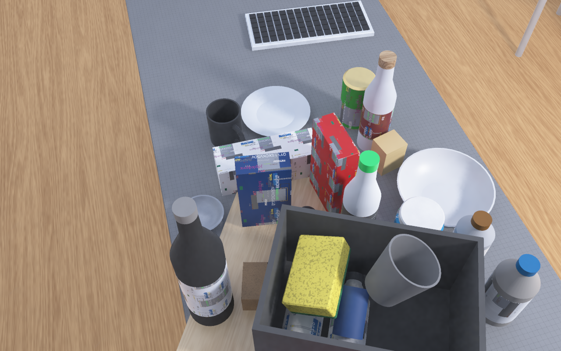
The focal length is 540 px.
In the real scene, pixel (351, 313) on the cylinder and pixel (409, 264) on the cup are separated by 0.112 m, point to point.
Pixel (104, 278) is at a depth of 1.687 m.
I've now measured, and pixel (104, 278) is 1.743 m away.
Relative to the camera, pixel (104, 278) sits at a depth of 1.743 m.
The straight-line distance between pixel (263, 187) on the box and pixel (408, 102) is 0.475 m.
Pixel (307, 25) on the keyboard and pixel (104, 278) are 1.036 m apart.
